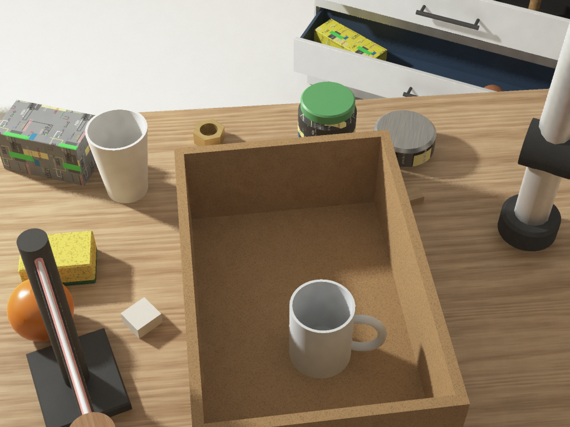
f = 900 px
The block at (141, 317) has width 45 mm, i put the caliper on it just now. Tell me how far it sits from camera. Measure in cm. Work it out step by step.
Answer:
Real span = 4.5 cm (as stated)
Edge pixels: (128, 327), (155, 308)
Apparent span = √((155 − 128)² + (327 − 308)²) = 33 px
Depth = focal length × real span / apparent span = 900 × 4.5 / 33 = 122.7 cm
